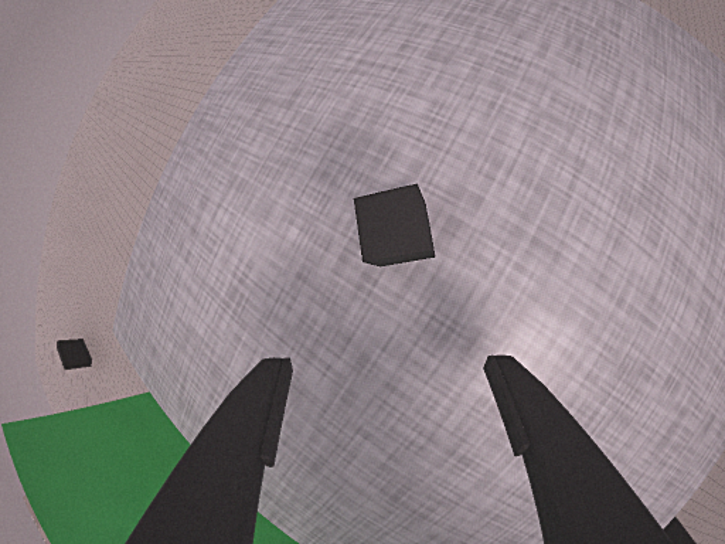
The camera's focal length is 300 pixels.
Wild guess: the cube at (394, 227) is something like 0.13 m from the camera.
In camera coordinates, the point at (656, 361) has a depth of 0.138 m.
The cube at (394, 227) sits 0.169 m from the camera.
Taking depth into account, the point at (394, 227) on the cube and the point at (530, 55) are 0.2 m apart.
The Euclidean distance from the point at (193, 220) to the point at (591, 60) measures 0.419 m.
